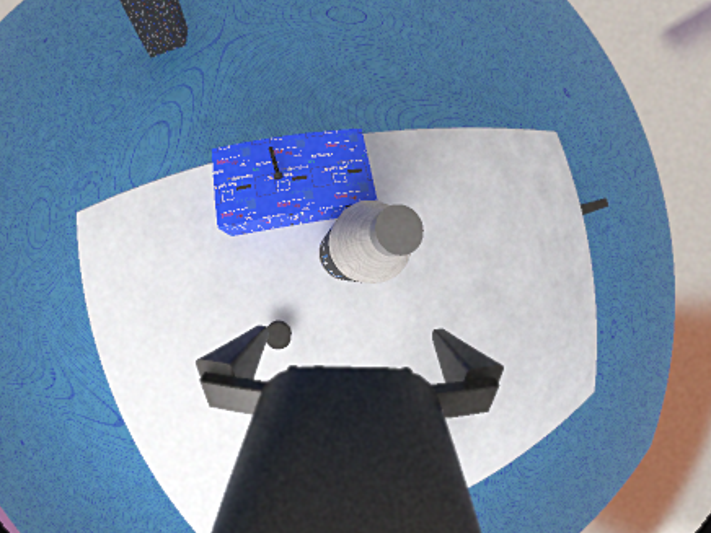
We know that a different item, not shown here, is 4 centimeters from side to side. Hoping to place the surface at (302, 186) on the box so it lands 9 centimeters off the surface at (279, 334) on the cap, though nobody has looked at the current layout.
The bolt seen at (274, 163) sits 25.3 centimeters from the camera.
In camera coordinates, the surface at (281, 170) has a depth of 26.1 centimeters.
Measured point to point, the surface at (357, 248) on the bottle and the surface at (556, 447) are 217.4 centimeters apart.
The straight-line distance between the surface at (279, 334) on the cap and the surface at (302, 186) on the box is 16.5 centimeters.
